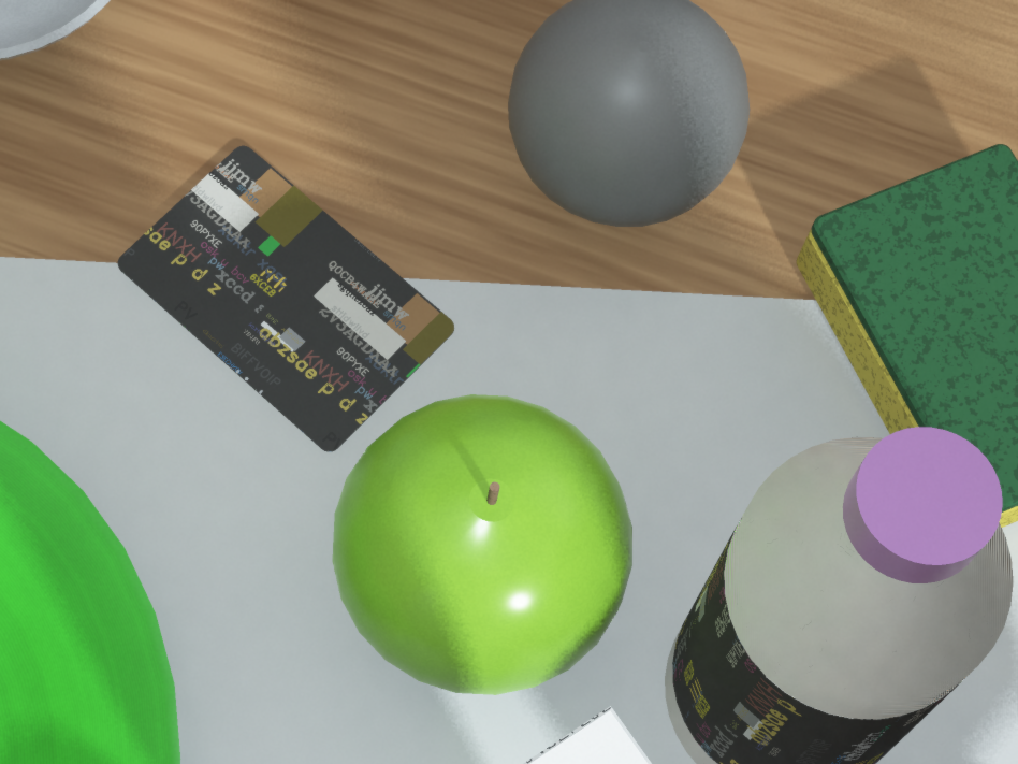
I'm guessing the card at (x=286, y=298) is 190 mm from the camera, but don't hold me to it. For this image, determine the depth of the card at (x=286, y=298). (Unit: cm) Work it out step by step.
Actual size: about 5.4 cm
Endpoints: (225, 363), (344, 229)
Size in pixels = sqrt((344 - 225)^2 + (363 - 229)^2) = 179 px
Focal length: about 2330 px
Depth = focal length * actual size / size in pixels = 2330 * 5.4 / 179 = 70.3 cm
